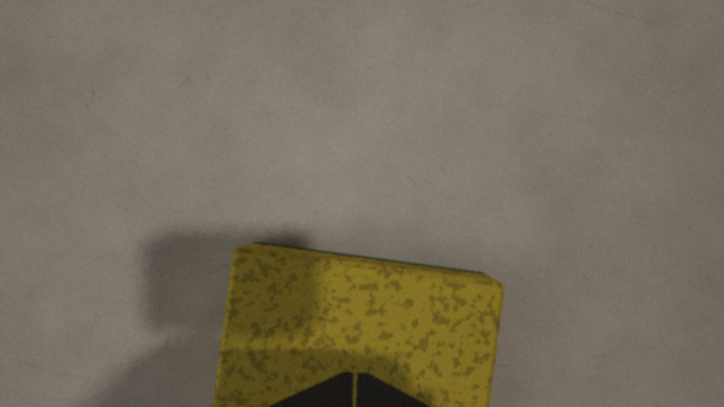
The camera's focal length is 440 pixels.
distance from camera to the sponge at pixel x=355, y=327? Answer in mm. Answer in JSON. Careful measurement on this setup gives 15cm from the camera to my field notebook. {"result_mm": 165}
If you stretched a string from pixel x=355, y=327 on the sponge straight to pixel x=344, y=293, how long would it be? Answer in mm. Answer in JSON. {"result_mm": 13}
